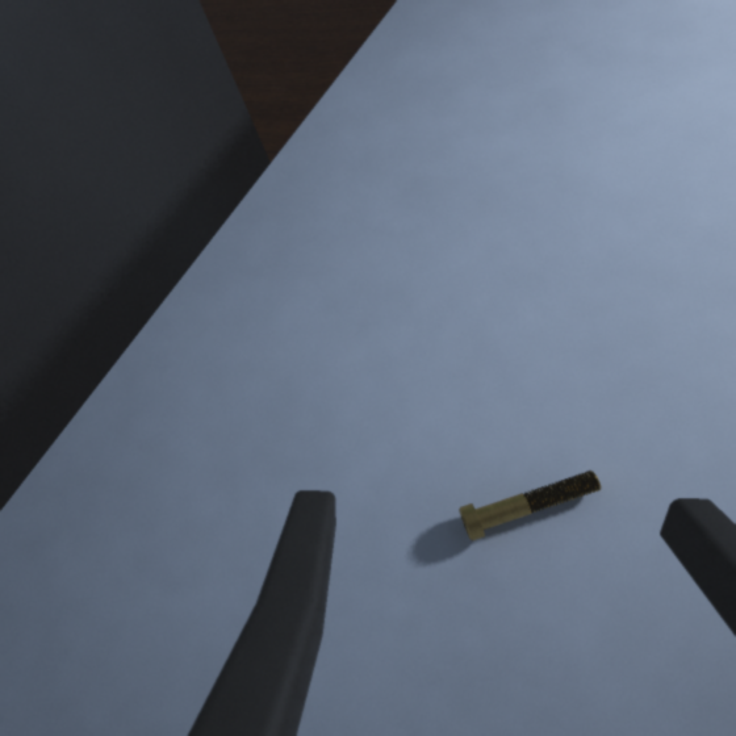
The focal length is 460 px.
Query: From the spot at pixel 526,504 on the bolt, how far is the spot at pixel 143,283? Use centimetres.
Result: 56.8 cm
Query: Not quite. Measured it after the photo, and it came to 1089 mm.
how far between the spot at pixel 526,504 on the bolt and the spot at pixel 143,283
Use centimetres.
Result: 108.9 cm
